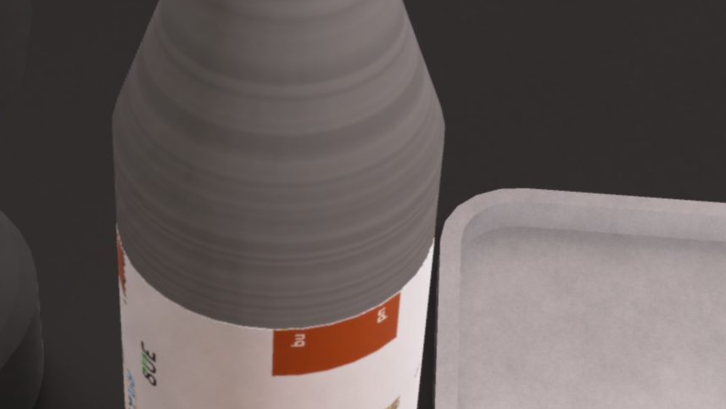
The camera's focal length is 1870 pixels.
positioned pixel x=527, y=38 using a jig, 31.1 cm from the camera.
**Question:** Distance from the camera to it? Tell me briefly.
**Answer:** 31.1 cm, going by the figure you gave.

